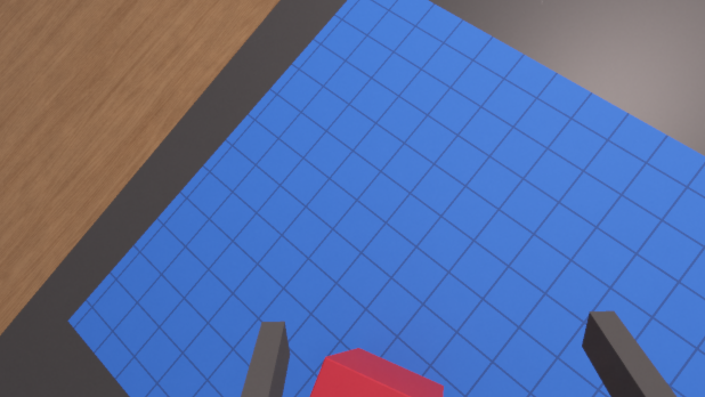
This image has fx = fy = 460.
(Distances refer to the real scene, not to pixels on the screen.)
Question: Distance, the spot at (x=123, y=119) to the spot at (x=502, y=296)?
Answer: My estimate is 135 cm.

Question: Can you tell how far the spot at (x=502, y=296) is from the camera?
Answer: About 28.2 cm.

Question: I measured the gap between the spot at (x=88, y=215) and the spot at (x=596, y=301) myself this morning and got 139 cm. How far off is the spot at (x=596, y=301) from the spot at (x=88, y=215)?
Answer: The answer is 139 cm.

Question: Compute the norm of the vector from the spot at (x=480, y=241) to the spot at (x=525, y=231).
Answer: It comes to 2.9 cm.

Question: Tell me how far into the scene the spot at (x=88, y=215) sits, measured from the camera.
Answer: Depth: 132.3 cm.

